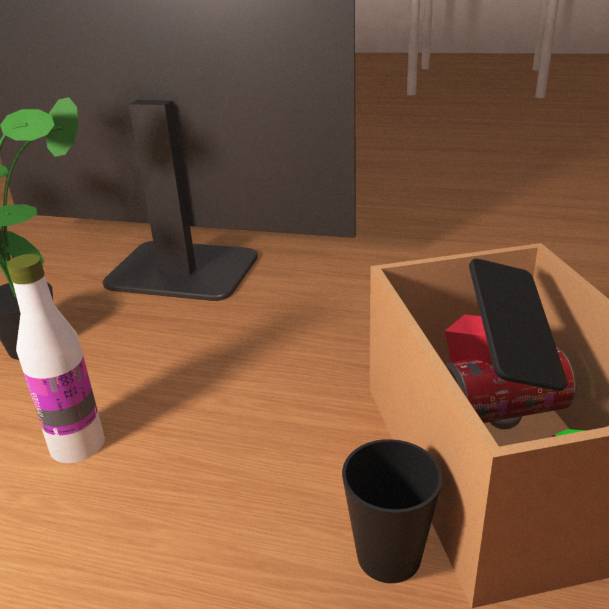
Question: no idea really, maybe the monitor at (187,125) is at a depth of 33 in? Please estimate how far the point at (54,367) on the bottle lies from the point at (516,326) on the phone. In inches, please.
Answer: About 18 in.

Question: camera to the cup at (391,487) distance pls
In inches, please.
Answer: About 23 in.

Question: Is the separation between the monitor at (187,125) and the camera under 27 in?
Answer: No.

